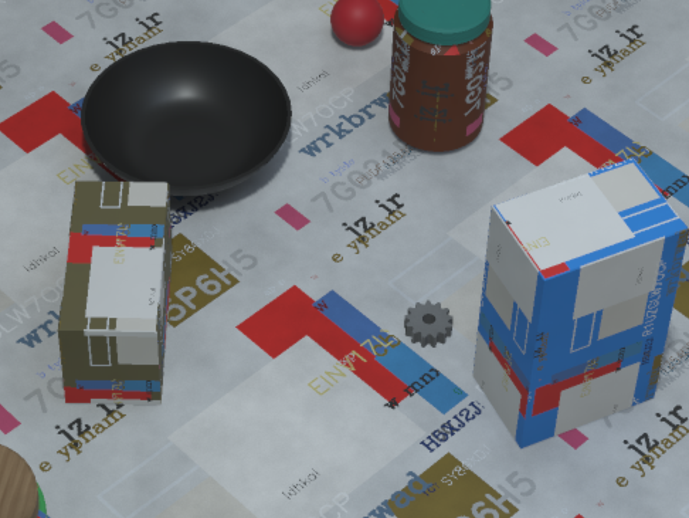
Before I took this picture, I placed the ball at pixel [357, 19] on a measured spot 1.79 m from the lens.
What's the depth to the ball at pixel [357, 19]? 1.79 m
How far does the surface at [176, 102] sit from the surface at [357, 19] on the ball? approximately 0.16 m
